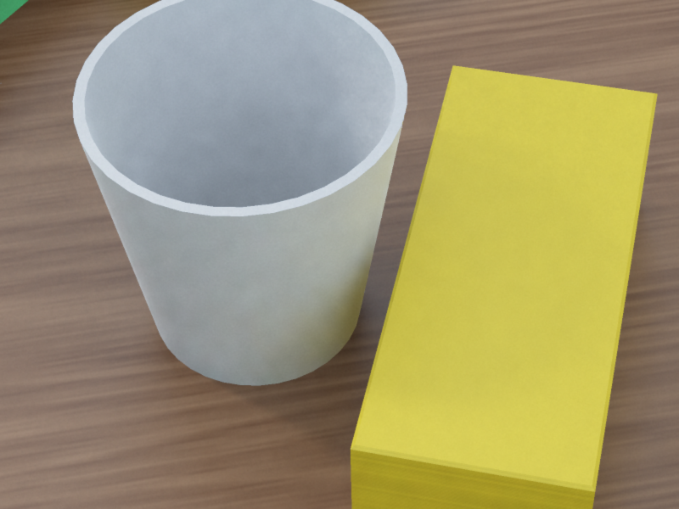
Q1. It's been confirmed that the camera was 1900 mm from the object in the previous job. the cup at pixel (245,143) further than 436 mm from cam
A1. yes

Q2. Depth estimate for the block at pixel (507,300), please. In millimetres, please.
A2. 474

